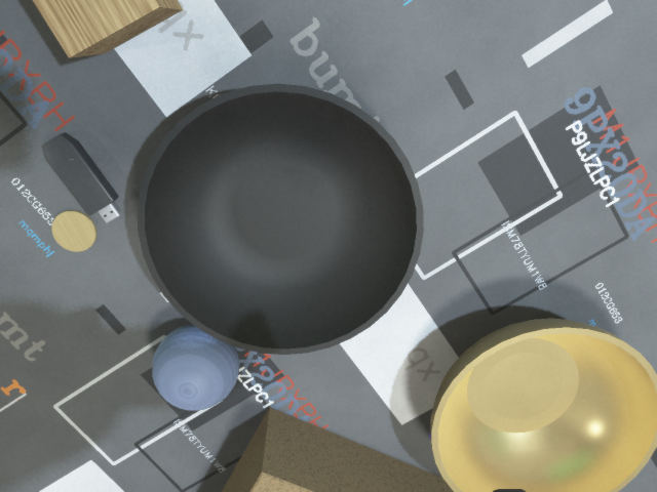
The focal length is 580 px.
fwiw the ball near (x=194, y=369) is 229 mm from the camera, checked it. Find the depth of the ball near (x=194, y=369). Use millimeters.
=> 229
